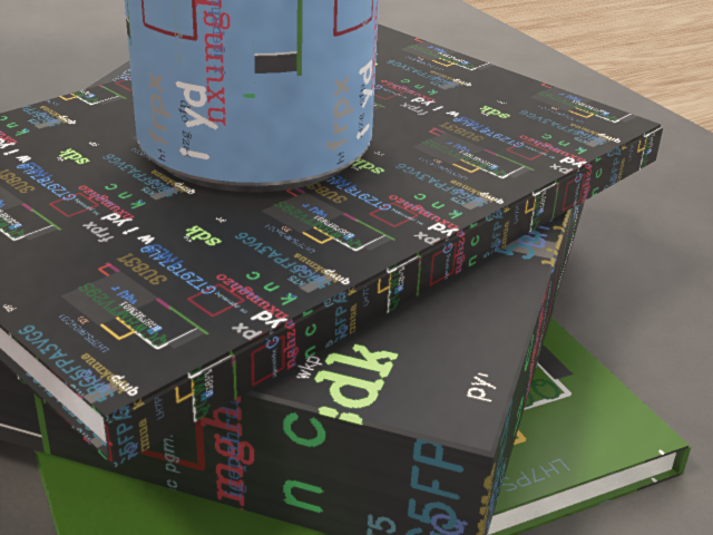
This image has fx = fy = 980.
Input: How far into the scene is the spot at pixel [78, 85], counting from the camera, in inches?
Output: ~18.2in
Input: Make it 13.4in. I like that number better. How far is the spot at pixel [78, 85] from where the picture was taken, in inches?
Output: ~18.2in
